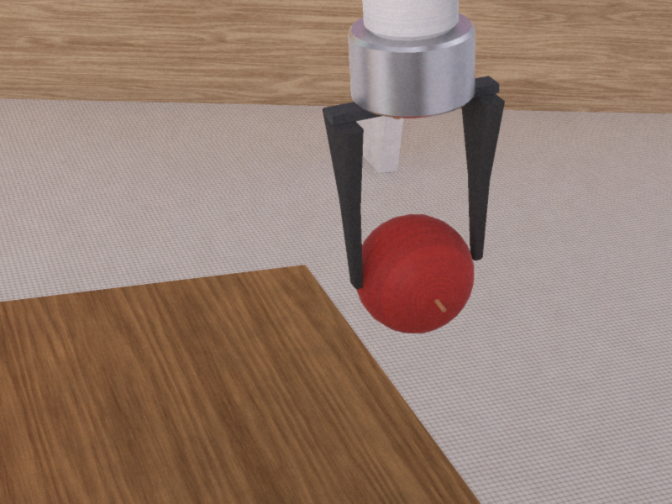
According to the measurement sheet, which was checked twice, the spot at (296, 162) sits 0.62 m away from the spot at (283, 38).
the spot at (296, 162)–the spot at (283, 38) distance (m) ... 0.62
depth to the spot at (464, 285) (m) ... 0.8
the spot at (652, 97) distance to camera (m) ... 4.84
